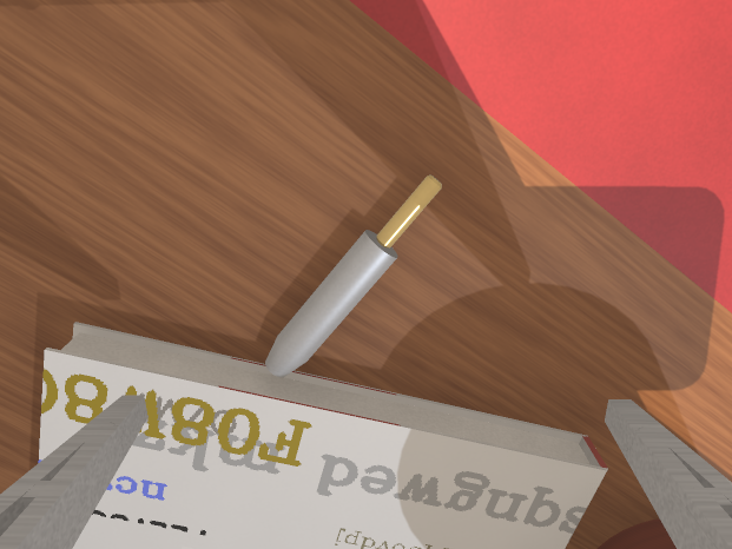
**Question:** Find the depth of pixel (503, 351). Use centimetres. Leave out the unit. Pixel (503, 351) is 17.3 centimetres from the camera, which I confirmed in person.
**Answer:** 17.3

